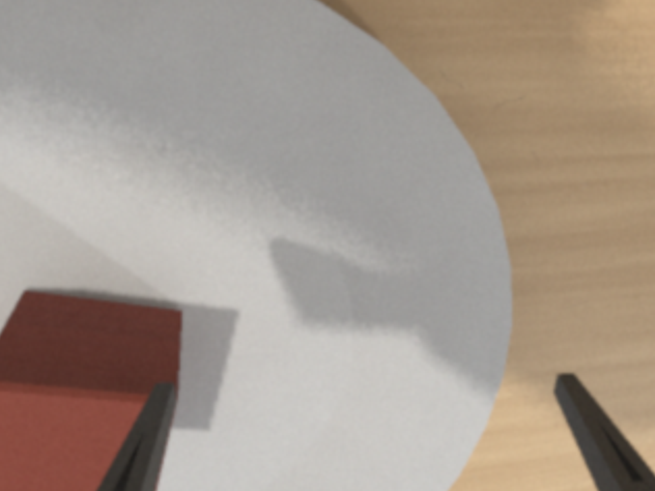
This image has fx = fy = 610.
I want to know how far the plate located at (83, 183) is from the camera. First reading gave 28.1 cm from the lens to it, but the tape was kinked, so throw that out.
17.3 cm
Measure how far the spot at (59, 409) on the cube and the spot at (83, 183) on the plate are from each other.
6.1 cm
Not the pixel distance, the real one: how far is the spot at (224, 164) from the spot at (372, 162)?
4.3 cm
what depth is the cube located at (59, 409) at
14.8 cm
